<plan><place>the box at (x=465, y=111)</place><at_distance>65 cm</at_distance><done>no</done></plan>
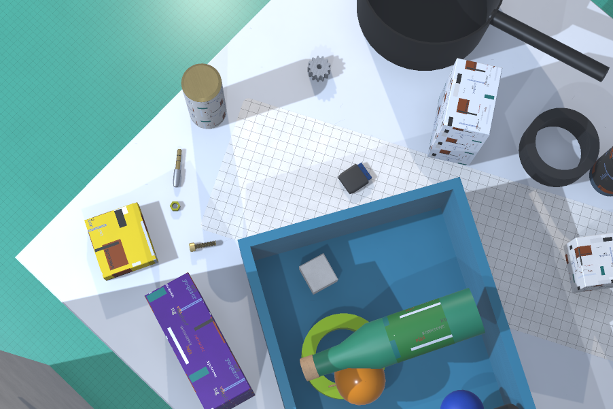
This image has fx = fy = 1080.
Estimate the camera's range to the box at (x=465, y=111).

138 cm.

